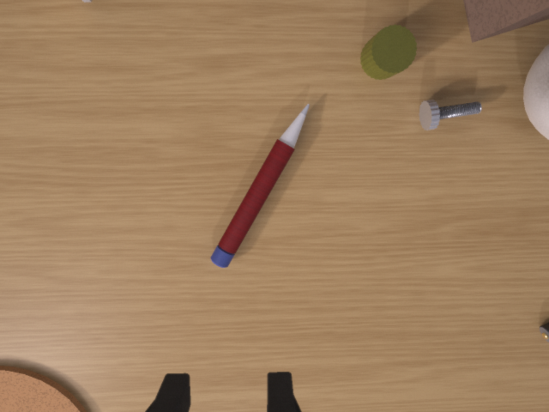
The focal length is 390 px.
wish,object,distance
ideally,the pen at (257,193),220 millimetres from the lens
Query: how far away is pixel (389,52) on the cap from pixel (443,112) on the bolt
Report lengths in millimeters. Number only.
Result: 41
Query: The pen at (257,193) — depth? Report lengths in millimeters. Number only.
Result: 188
